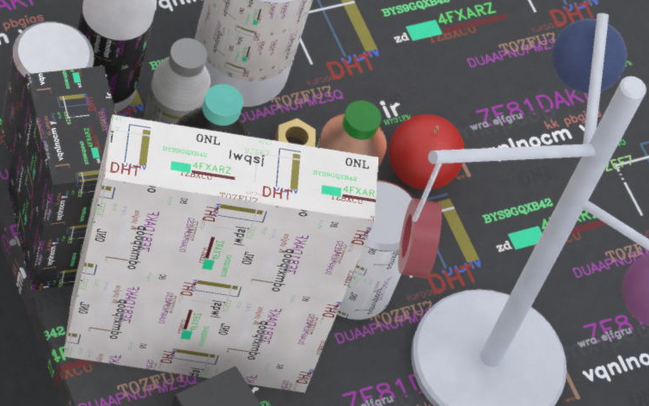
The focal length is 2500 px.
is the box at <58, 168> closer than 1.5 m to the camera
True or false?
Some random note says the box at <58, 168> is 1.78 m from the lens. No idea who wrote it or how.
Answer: false
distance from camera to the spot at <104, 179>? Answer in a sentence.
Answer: The z-distance from the camera to the spot at <104, 179> is 1.79 m.
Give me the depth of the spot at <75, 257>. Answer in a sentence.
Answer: Measured from the camera, the spot at <75, 257> is 2.01 m away.
